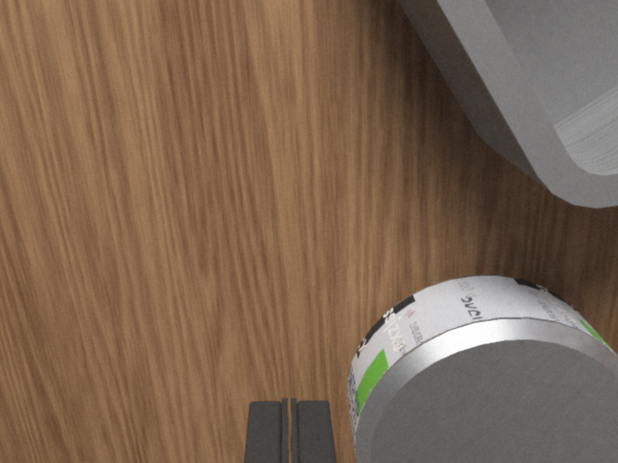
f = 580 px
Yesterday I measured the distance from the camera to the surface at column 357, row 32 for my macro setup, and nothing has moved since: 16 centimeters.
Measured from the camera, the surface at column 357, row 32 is 16 centimeters away.
